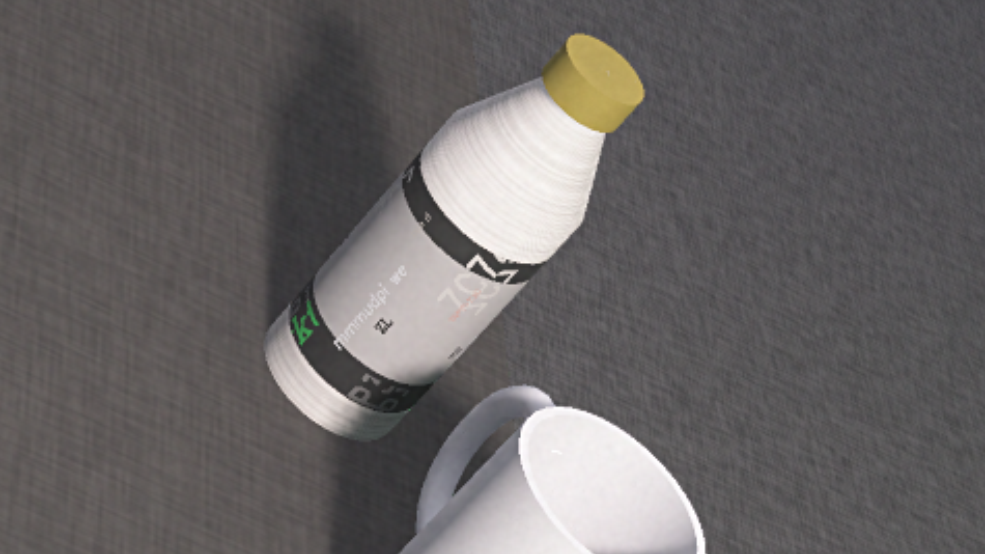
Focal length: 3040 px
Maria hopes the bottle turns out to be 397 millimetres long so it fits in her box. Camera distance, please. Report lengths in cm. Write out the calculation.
Physical size ≈ 15.9 cm
Endpoints: (299, 408), (619, 56)
Size in pixels = √((619 - 299)² + (408 - 56)²) = 476 px
Depth = focal length × physical size / size in pixels = 3040 × 15.9 / 476 = 101.5 cm
